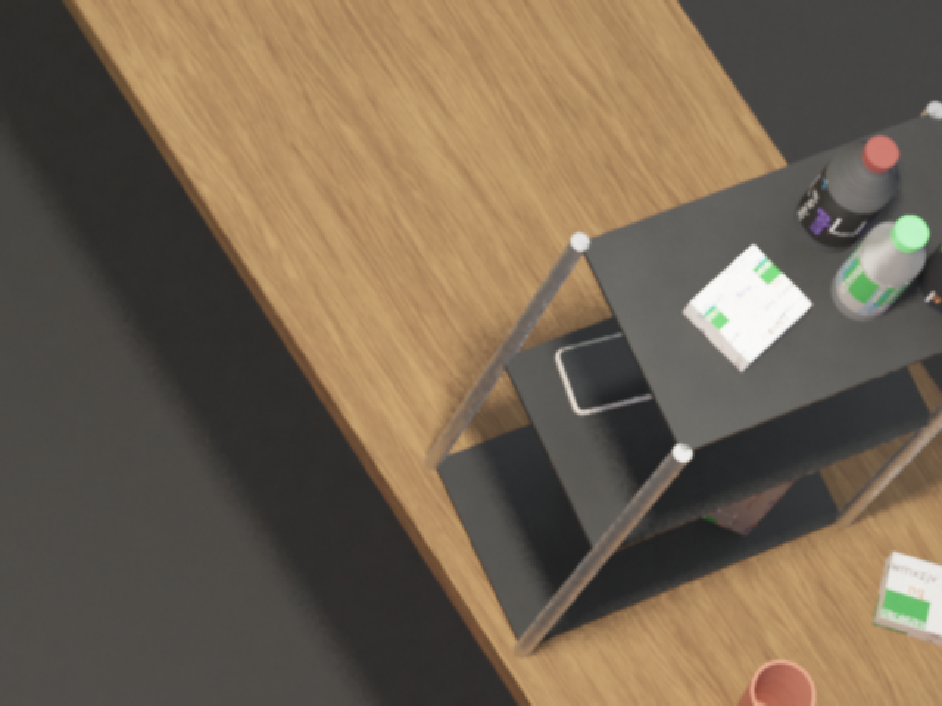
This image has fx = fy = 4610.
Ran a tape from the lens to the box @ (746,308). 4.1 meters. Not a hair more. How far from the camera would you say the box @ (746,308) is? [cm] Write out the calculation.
Distance ≈ 410.0 cm (given)
Answer: 410.0 cm
